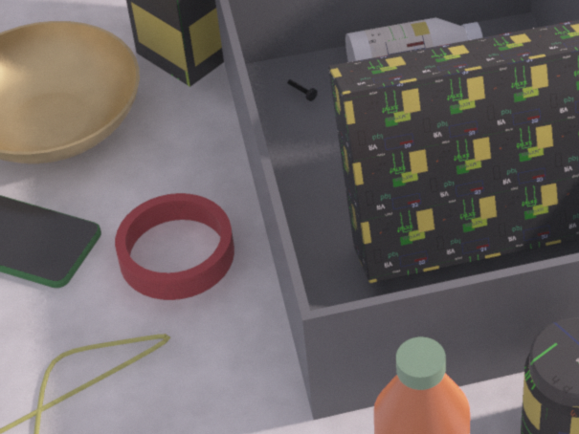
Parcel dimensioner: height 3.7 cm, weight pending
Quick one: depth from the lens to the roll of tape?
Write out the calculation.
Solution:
True span ≈ 9.2 cm
Edge pixels: (118, 260), (232, 232)
Span in the image = √((232 - 118)² + (260 - 232)²) = 117 px
Focal length ≈ 1500 px
Distance = focal length · true span / span in the image = 1500 · 9.2 / 117 = 117.9 cm
